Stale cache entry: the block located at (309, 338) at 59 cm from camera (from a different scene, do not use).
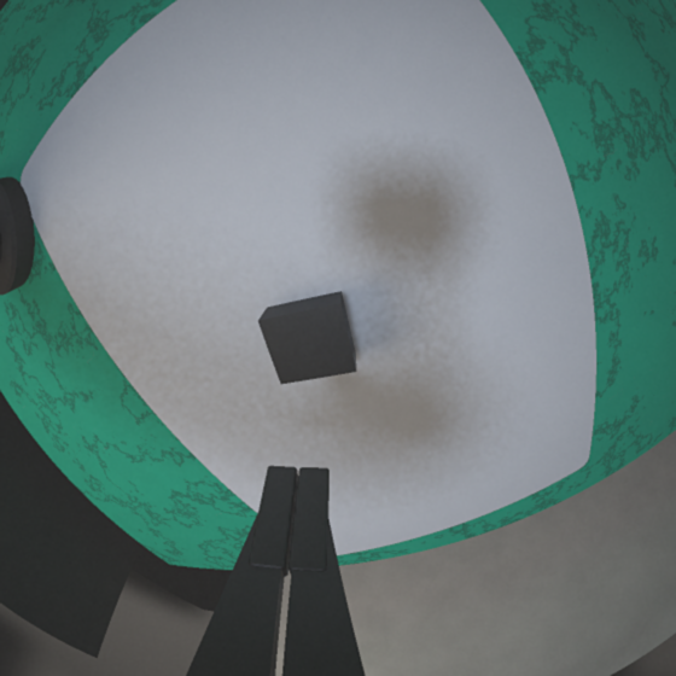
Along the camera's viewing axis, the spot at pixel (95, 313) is 16 cm out.
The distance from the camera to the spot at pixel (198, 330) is 16 cm.
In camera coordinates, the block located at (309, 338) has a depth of 14 cm.
